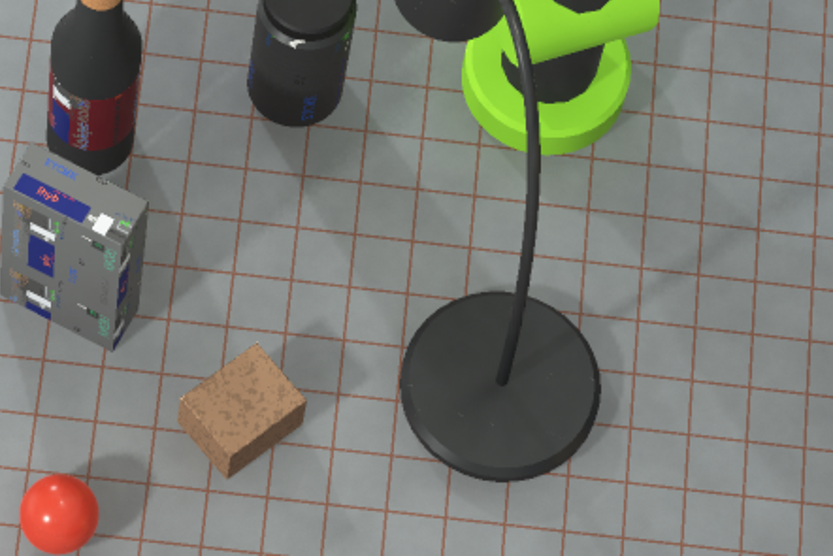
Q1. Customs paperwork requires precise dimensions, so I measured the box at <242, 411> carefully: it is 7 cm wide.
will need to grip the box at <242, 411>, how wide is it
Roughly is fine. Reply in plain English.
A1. 7 cm

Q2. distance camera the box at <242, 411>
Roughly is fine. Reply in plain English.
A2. The camera is 286 cm from the box at <242, 411>.

